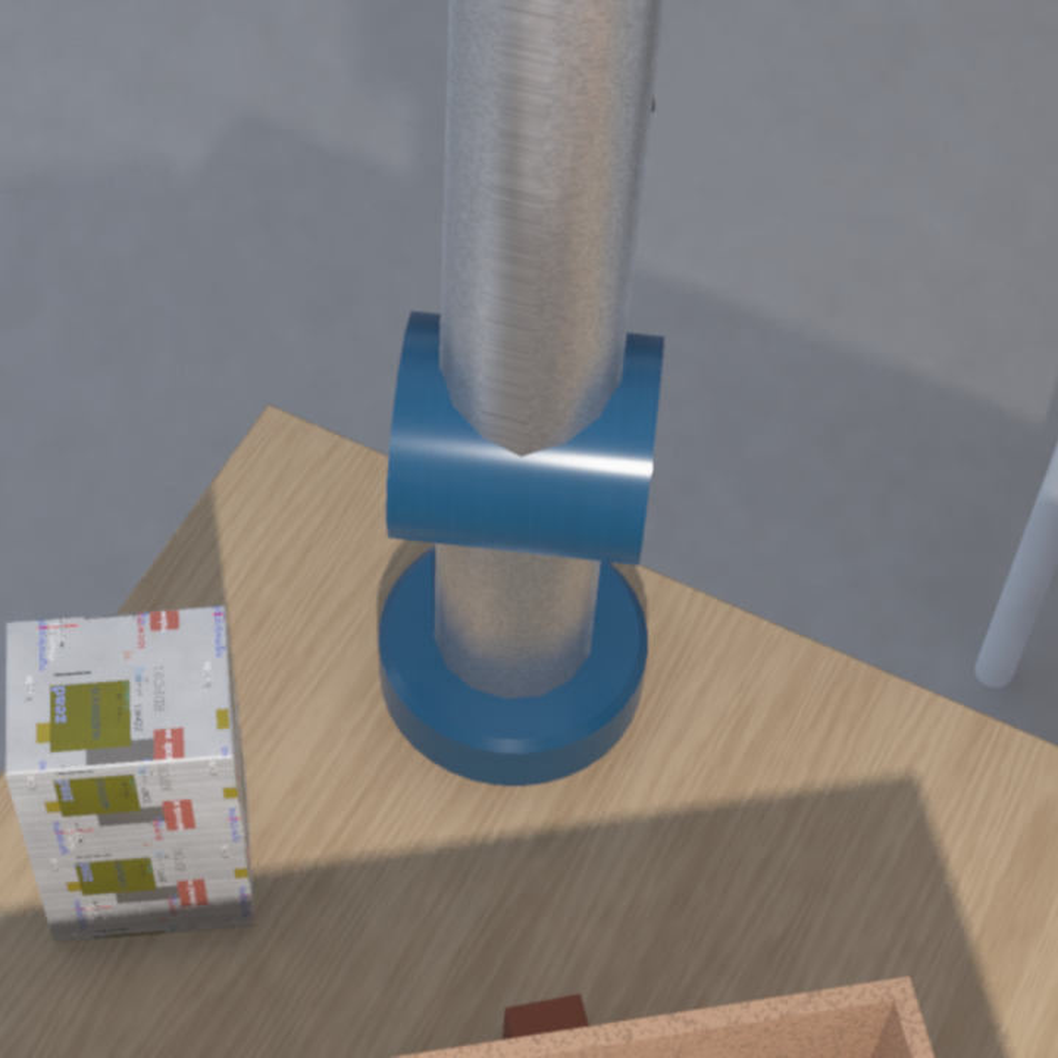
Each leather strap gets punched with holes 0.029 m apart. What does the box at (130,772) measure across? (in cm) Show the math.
Depth ~ 82.6 cm
Edge pixels: (8, 783), (242, 766)
Size in pixels = sqrt((242 - 8)**2 + (783 - 766)**2) = 235 px
Focal length ~ 2370 px
Real size = depth * size in pixels / focal length = 82.6 * 235 / 2370 = 8.2 cm
